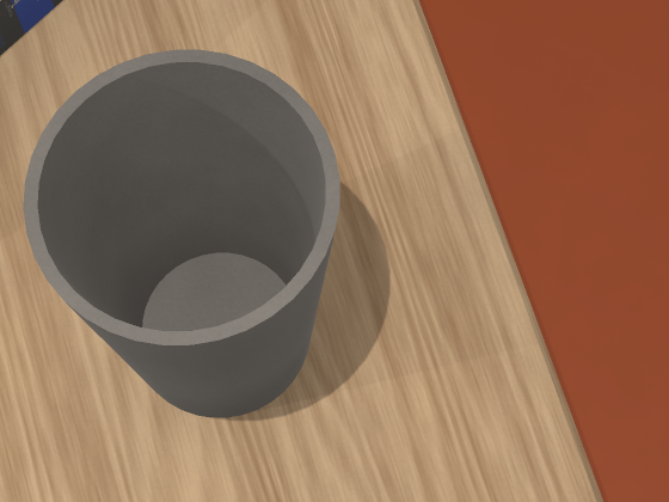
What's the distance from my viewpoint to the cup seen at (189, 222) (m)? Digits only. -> 0.461
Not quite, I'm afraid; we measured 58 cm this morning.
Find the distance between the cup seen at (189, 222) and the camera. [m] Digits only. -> 0.58
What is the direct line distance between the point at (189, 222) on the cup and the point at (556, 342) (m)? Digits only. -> 1.254
